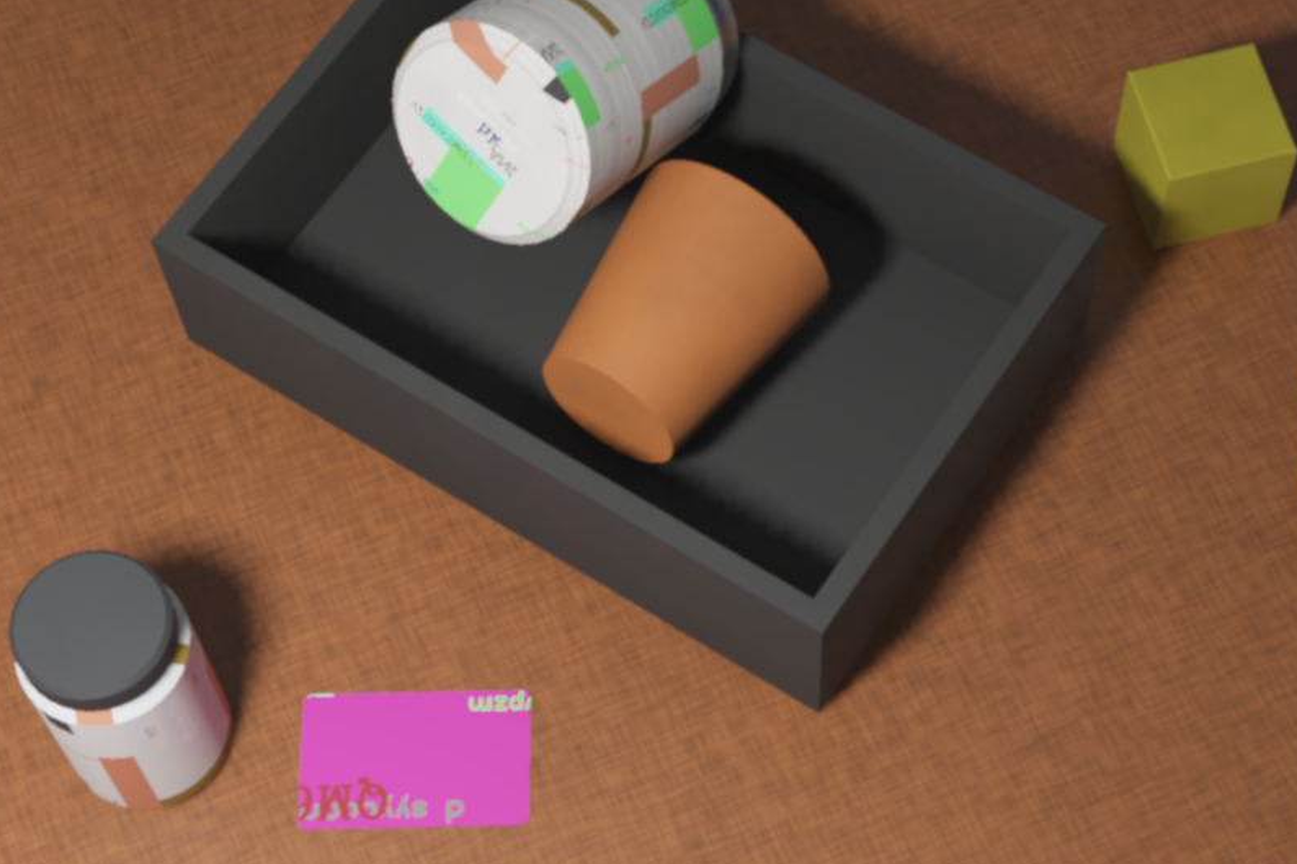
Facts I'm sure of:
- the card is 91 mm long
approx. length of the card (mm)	91
